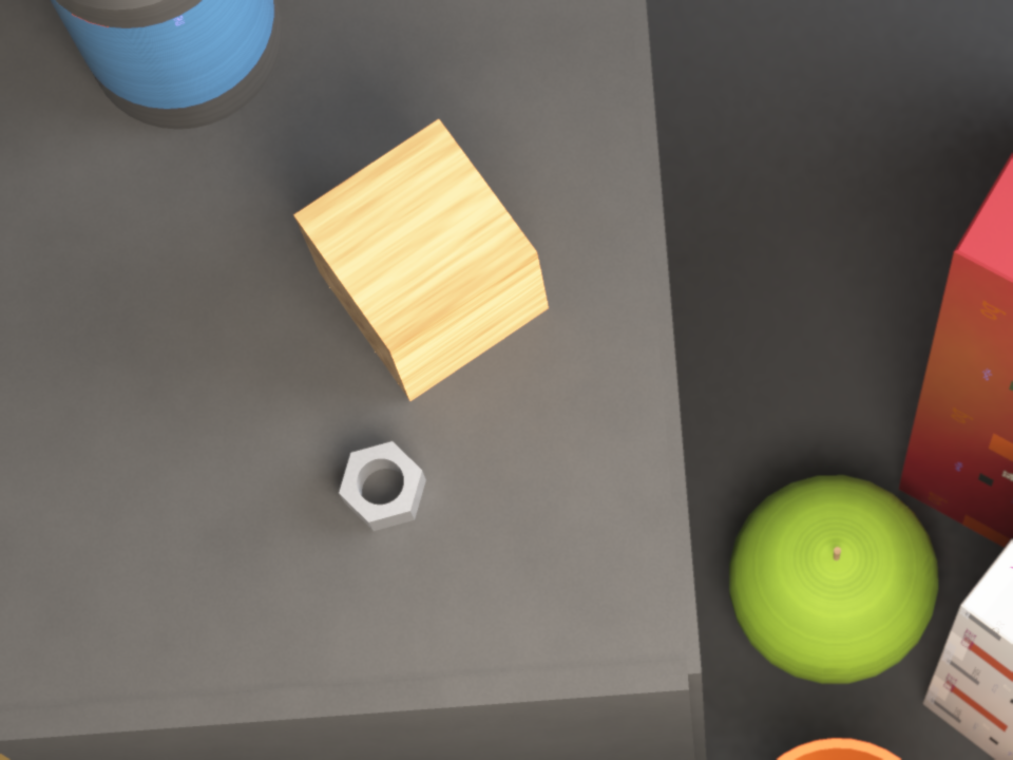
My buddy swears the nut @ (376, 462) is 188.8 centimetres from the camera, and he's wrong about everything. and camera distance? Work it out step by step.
Actual span ≈ 2.3 cm
Edges: (351, 454), (414, 517)
Apparent span = √((414 - 351)² + (517 - 454)²) = 89 px
Focal length ≈ 2700 px
Depth = focal length × actual span / apparent span = 2700 × 2.3 / 89 = 69.8 cm
